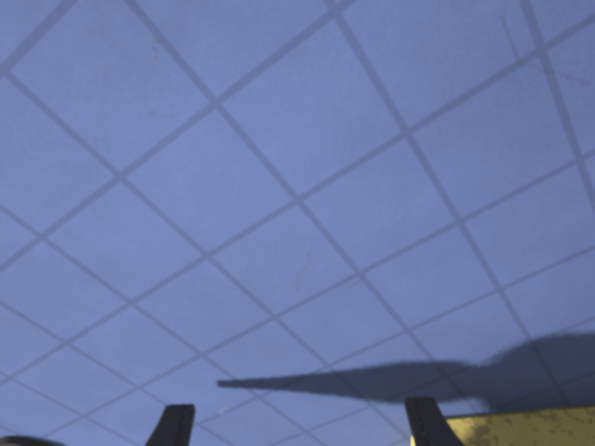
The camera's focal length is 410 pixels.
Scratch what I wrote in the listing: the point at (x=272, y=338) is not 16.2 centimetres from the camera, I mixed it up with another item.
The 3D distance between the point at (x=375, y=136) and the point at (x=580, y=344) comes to 10.1 centimetres.
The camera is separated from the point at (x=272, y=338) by 12.4 centimetres.
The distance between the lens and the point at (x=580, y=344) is 12.9 centimetres.
